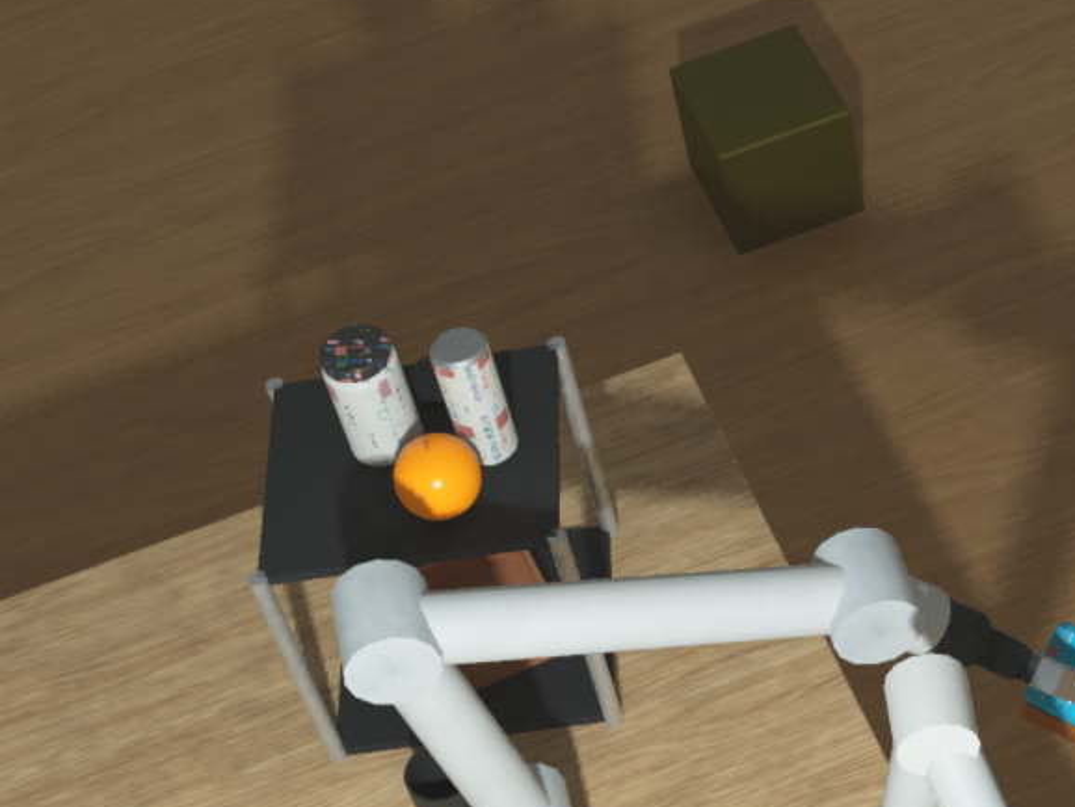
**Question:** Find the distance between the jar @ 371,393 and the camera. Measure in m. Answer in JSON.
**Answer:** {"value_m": 2.36}

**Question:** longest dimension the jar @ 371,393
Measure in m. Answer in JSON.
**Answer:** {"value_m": 0.13}

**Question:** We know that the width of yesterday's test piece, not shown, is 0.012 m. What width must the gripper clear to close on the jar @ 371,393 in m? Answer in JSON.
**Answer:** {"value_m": 0.07}

